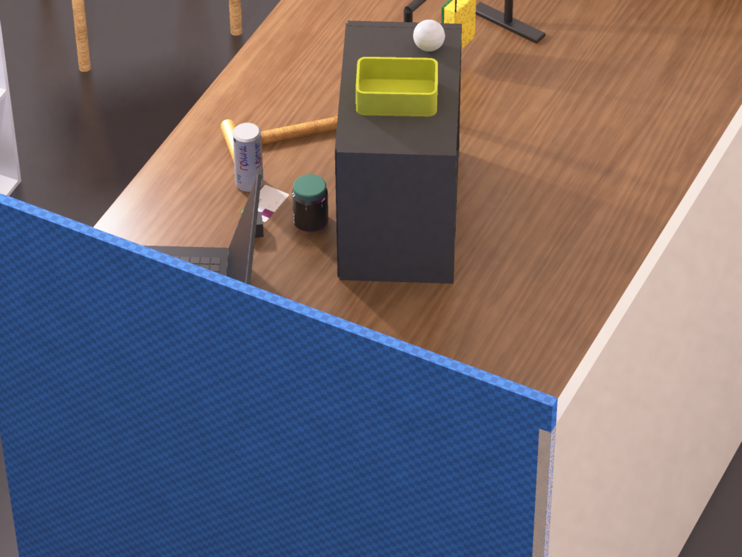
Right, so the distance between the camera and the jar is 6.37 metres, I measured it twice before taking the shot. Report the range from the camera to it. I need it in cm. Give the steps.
Depth = 637.0 cm (from the question)
Answer: 637.0 cm
